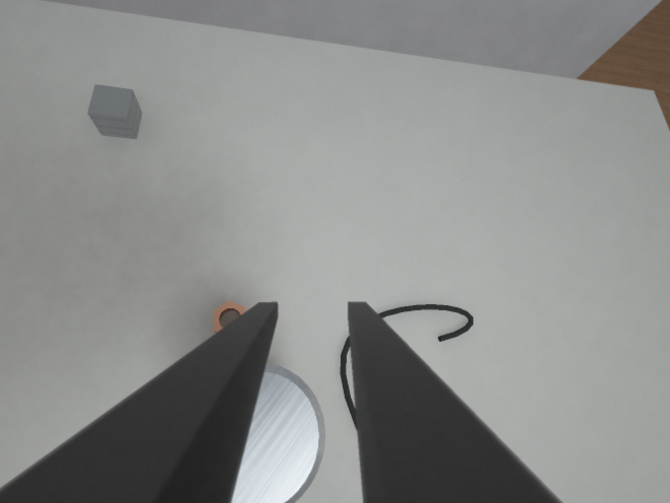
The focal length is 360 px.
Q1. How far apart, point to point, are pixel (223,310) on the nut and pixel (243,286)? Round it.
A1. About 0.03 meters.

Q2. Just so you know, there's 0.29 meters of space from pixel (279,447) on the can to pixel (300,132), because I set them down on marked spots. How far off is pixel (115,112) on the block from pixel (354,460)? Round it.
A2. About 0.34 meters.

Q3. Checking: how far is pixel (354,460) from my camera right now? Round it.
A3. About 0.28 meters.

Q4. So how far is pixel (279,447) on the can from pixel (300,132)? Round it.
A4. 0.29 meters.

